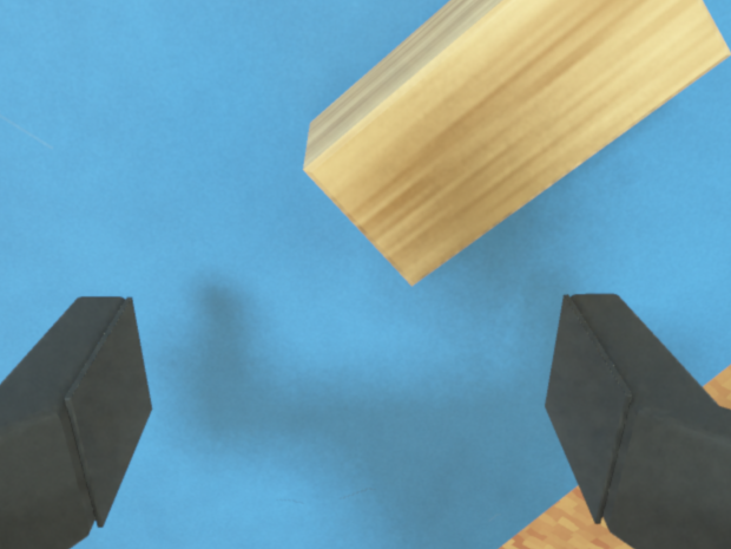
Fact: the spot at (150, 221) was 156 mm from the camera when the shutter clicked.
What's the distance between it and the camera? The distance between the lens and the spot at (150, 221) is 156 mm.
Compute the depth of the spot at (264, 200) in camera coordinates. The spot at (264, 200) is at a depth of 154 mm.
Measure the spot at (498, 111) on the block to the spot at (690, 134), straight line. A string stretched from the spot at (498, 111) on the block to the spot at (690, 134) would measure 65 mm.
